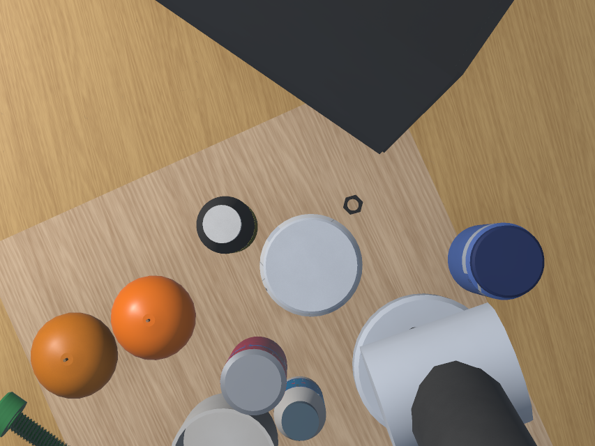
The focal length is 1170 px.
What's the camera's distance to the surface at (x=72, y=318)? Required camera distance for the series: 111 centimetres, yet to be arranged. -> 101.4 centimetres
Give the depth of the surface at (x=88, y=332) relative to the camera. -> 100.5 centimetres
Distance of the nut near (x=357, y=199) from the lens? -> 106 centimetres
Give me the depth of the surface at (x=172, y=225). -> 106.7 centimetres
